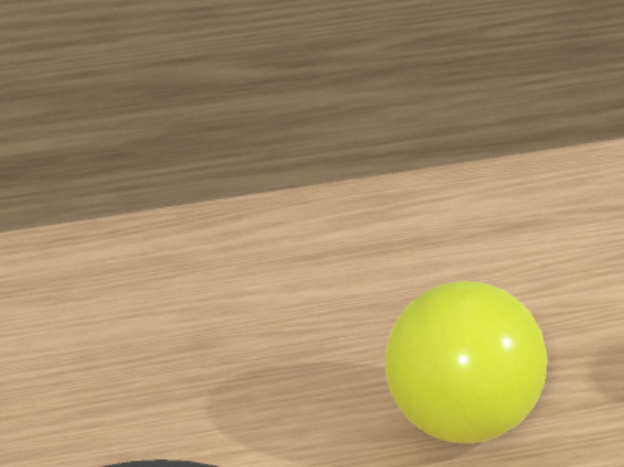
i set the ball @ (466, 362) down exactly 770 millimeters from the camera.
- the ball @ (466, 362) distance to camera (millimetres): 770
